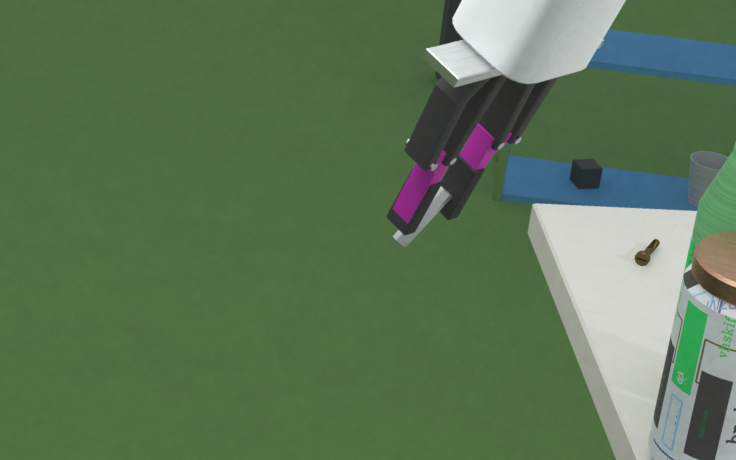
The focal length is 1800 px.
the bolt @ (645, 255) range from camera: 136 centimeters
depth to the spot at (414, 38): 365 centimeters
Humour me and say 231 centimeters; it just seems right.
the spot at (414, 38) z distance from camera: 365 centimeters
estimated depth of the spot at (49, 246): 272 centimeters
